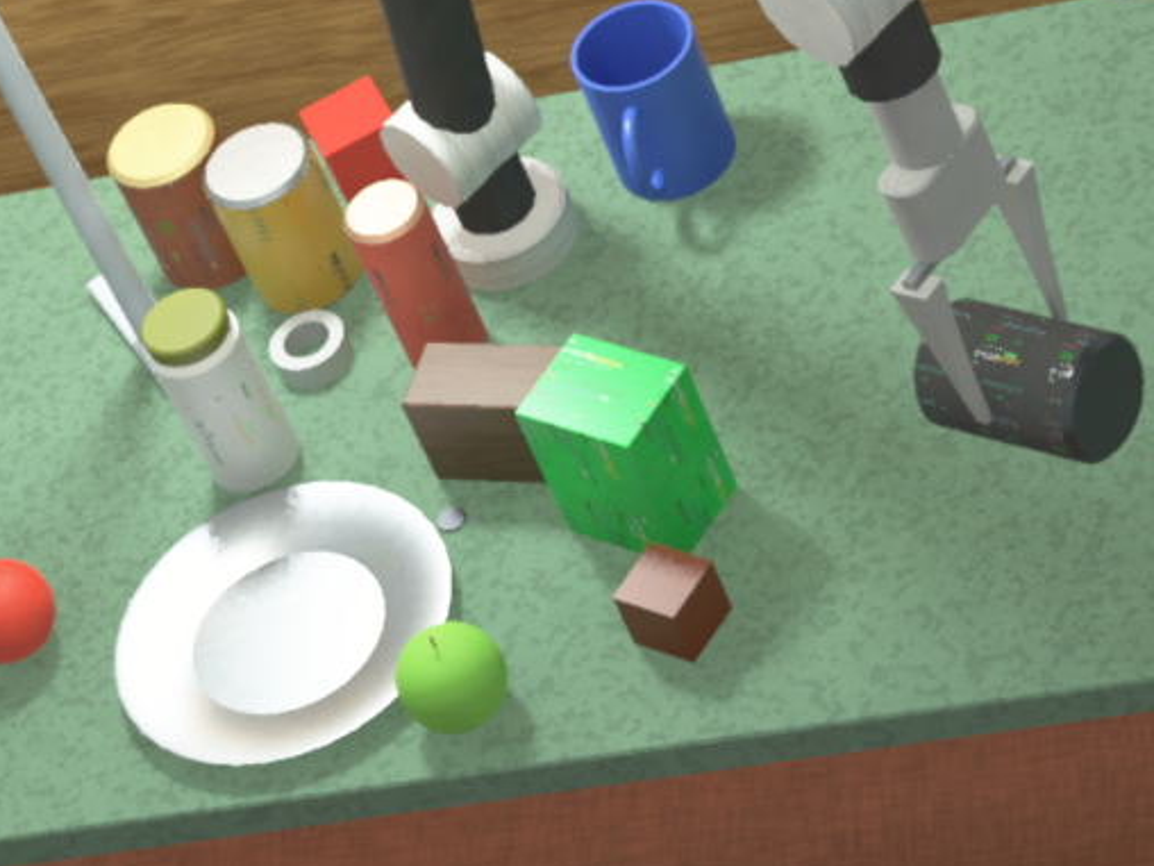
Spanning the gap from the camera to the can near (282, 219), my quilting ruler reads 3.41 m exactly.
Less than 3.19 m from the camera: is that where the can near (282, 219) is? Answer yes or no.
no
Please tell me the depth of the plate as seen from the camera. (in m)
3.28 m
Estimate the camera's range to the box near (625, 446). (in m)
3.11 m
